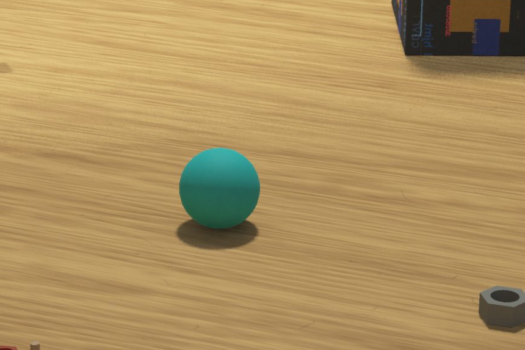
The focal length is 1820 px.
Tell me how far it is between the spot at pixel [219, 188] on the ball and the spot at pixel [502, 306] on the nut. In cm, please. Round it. 13cm.
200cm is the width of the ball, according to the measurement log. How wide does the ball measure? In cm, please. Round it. I think there's been a mix-up: it looks like 3cm, not 200cm.
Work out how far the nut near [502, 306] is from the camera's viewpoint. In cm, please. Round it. 65cm.
